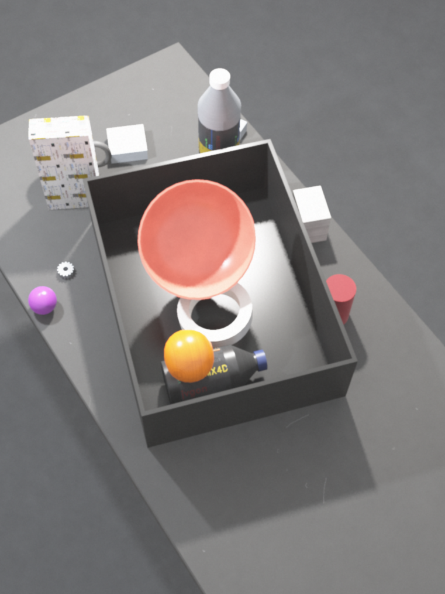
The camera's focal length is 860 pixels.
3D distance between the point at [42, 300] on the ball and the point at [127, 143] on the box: 33.5 cm
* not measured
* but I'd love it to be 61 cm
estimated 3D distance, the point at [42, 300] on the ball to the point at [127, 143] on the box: 33.5 cm
